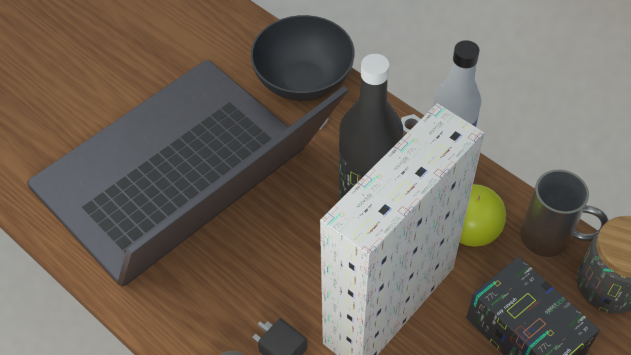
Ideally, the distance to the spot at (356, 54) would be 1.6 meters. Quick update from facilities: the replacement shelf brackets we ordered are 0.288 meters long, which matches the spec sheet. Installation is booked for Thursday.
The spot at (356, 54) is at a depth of 2.438 meters.
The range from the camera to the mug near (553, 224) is 1.106 meters.
